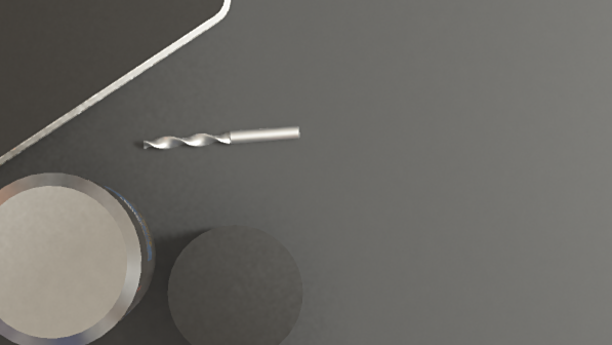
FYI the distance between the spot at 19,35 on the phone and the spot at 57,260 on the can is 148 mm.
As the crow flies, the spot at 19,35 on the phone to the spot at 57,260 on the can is 148 mm.
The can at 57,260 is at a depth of 570 mm.
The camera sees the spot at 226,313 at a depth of 662 mm.
